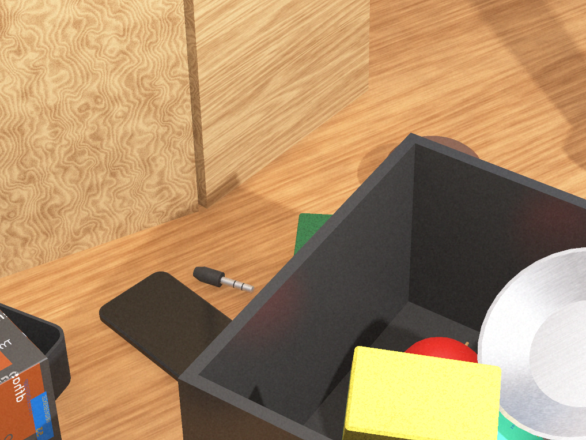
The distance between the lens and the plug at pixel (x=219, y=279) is 135.5 centimeters.
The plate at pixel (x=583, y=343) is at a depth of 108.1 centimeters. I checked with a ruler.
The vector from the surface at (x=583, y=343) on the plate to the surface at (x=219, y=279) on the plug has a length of 35.2 centimeters.
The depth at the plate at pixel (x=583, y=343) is 108.1 centimeters.
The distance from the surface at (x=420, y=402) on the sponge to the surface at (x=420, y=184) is 24.2 centimeters.
